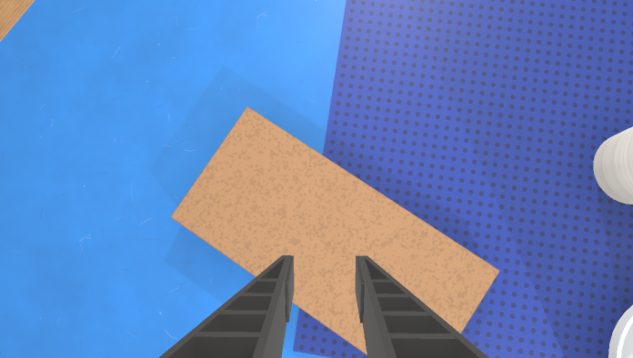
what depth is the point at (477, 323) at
~29.8 cm

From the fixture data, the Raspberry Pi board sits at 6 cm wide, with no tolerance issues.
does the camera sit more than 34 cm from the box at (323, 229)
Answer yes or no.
no

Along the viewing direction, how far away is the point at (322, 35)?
~33.3 cm

